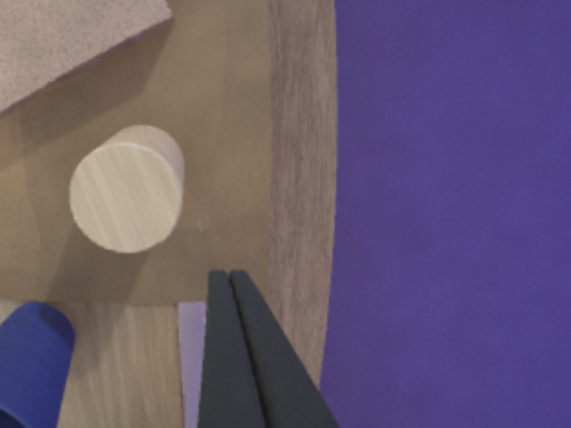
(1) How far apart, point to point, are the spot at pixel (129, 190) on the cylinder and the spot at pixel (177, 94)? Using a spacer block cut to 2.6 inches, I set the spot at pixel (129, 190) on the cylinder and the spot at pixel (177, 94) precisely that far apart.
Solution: 2.6 inches
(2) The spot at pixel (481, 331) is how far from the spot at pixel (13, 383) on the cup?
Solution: ~16 inches
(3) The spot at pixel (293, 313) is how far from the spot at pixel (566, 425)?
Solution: ~26.5 inches
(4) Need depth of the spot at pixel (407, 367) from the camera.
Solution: ~22.1 inches
